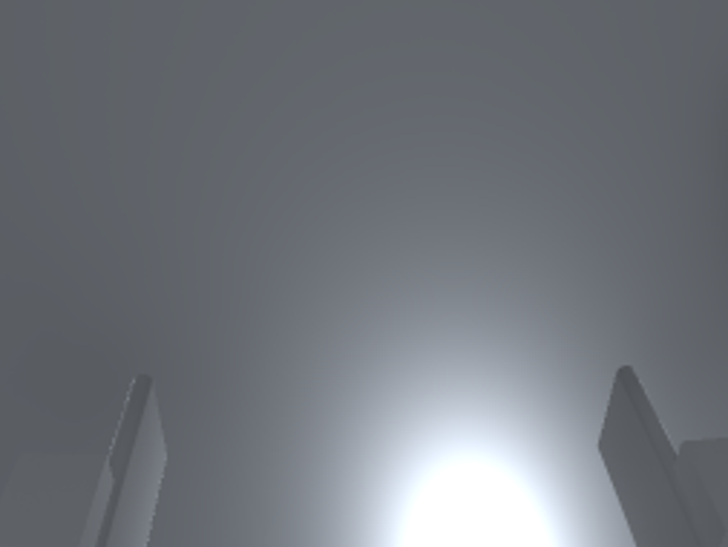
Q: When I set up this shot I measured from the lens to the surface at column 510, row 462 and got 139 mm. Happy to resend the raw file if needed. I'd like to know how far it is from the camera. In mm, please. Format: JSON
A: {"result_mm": 139}
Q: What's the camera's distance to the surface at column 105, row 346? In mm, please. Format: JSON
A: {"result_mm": 122}
